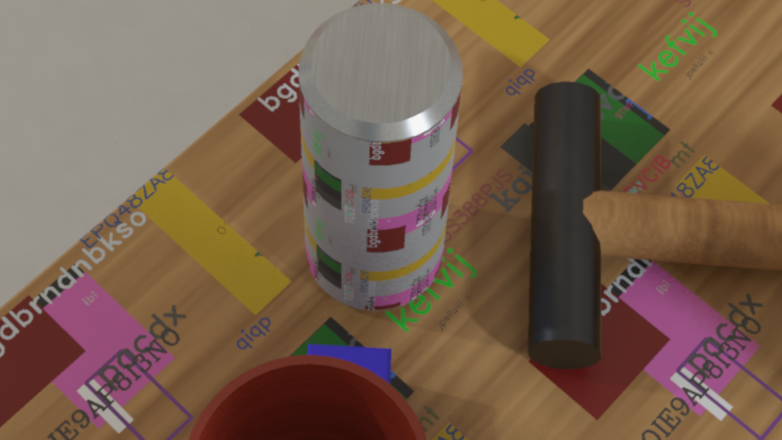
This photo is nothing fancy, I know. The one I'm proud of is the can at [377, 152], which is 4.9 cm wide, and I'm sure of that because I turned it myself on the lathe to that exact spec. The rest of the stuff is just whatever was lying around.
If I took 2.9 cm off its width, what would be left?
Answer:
2 cm.
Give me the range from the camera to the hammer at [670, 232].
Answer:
59.5 cm.
